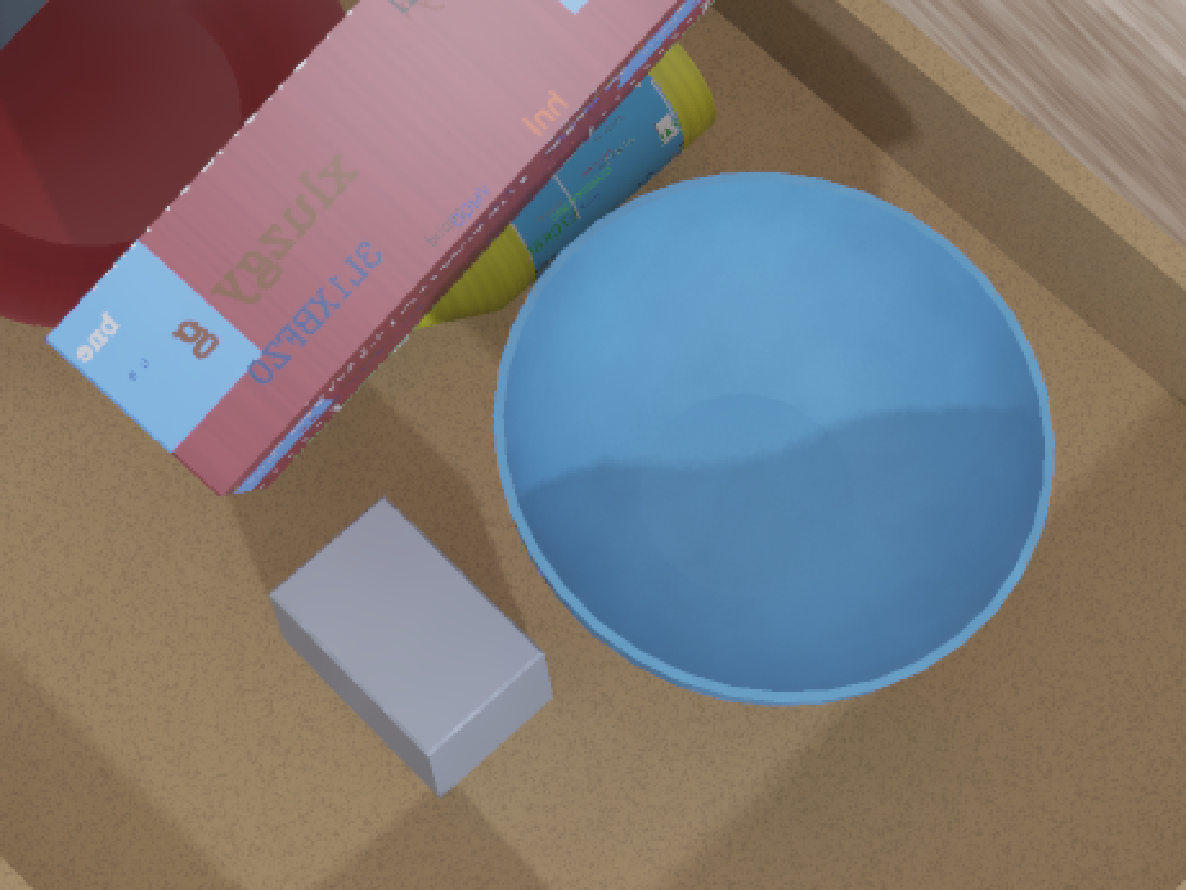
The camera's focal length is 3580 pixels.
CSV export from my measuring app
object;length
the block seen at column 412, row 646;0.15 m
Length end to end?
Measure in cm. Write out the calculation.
True size ≈ 15.0 cm (as stated)
Answer: 15.0 cm
